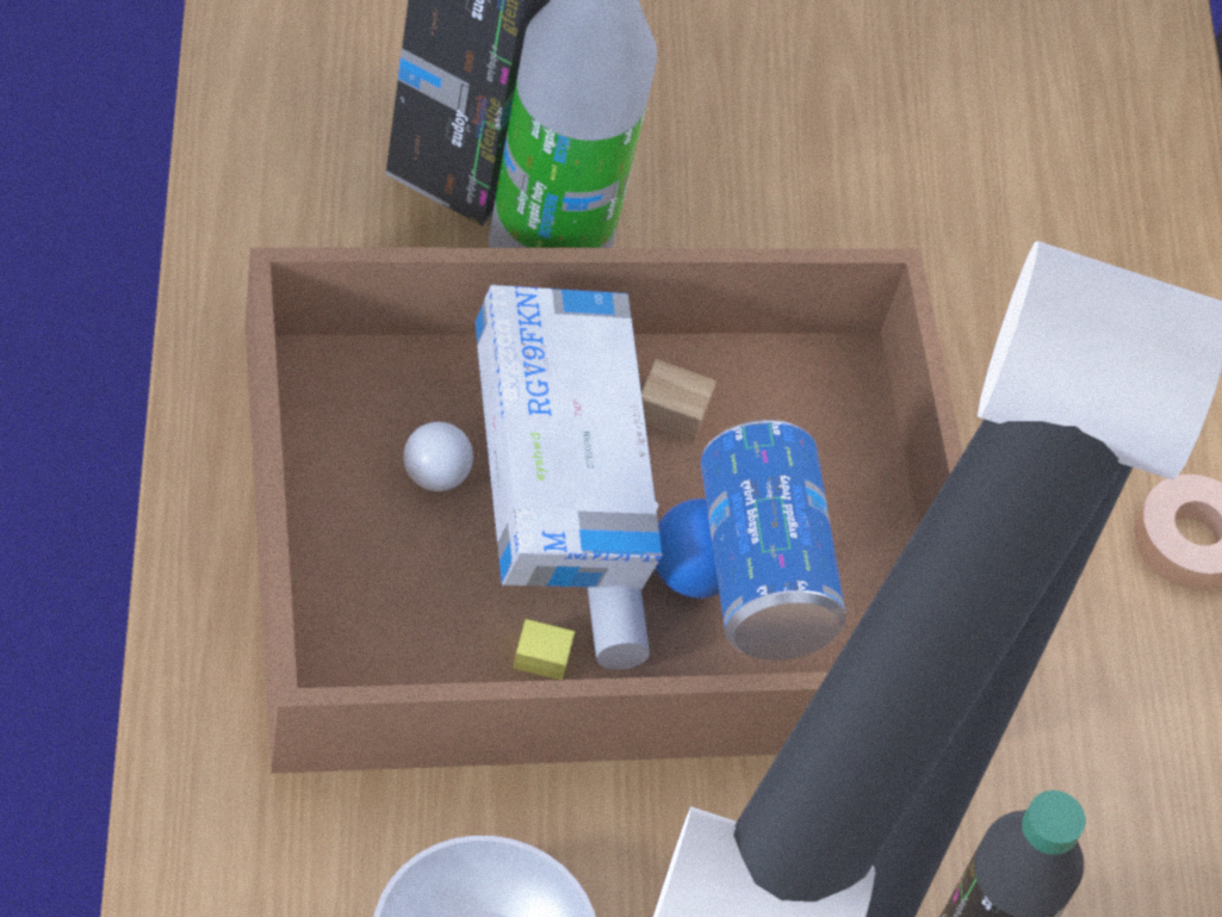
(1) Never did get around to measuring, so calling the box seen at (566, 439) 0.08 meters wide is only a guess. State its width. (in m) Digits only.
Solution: 0.09
